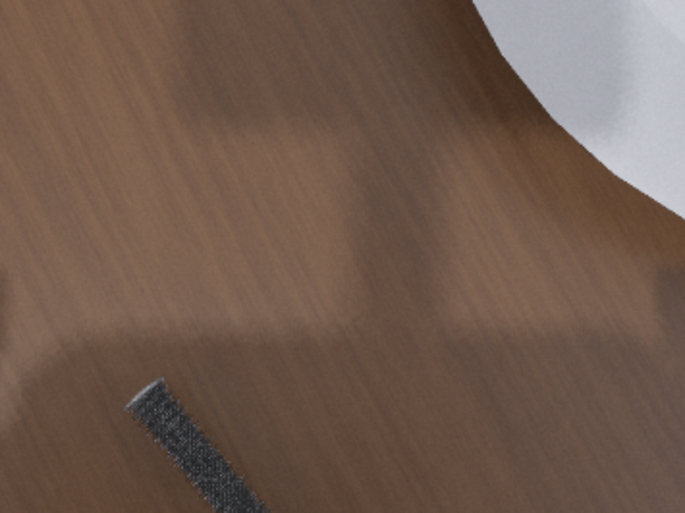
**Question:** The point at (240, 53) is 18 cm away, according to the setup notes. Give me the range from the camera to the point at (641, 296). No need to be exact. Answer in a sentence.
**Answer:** The depth of the point at (641, 296) is 18 cm.

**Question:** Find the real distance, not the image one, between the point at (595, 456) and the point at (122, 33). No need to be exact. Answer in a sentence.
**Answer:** Going straight from the point at (595, 456) to the point at (122, 33) covers 9 cm.

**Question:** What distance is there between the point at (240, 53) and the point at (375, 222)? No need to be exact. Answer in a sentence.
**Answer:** Going straight from the point at (240, 53) to the point at (375, 222) covers 3 cm.

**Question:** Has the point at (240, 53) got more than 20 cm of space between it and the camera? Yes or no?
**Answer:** no

